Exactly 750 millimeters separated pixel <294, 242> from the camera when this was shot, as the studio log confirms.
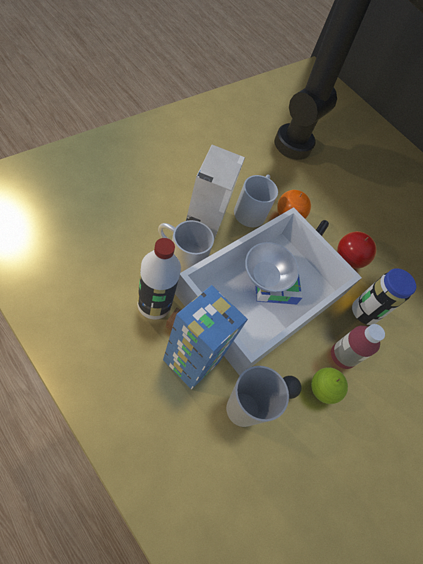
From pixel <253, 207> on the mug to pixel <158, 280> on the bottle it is 260 millimeters.
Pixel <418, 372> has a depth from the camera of 682 millimeters.
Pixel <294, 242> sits 750 millimeters from the camera.
